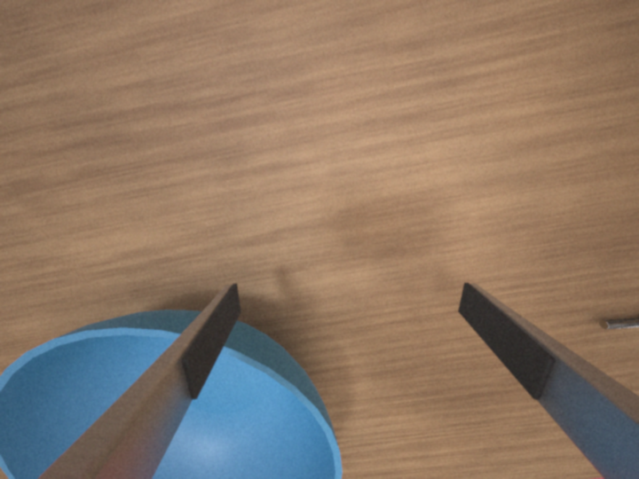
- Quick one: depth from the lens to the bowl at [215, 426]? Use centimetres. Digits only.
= 16.4
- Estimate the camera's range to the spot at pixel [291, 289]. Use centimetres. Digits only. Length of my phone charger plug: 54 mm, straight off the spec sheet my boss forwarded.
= 13.6
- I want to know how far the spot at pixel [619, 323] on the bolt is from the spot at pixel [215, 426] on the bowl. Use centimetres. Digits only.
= 25
